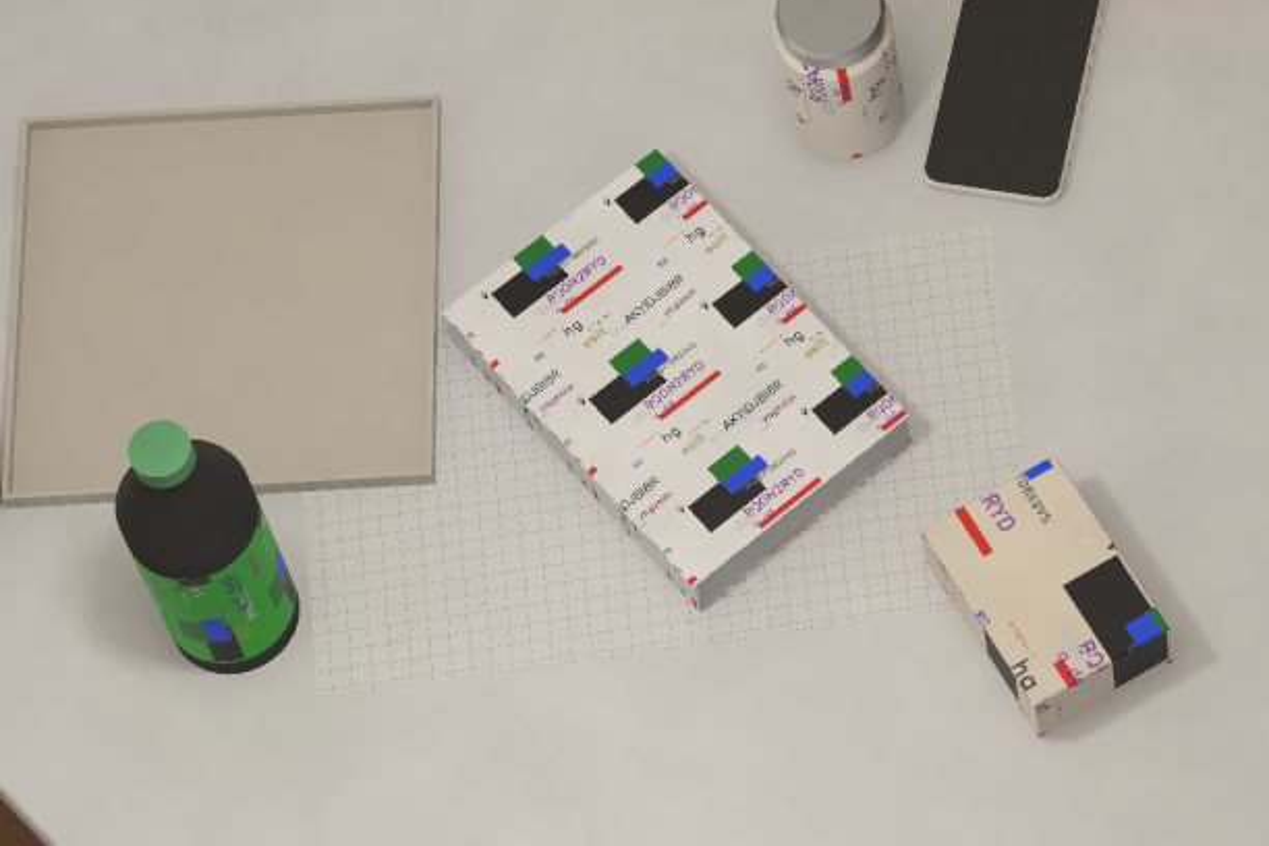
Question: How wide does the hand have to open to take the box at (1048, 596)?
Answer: 0.08 m

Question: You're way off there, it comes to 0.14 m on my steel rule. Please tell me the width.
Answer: 0.14 m

